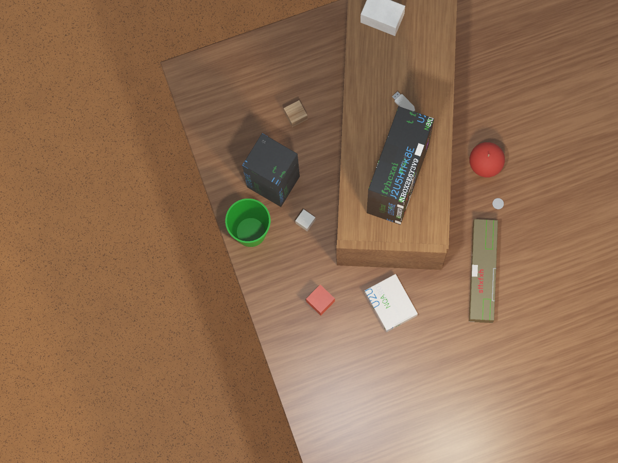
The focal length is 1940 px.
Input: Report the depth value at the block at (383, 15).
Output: About 11.4 ft
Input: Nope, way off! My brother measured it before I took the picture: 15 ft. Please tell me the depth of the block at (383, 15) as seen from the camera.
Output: 15 ft
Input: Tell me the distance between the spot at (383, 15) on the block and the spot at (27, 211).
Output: About 5.9 ft
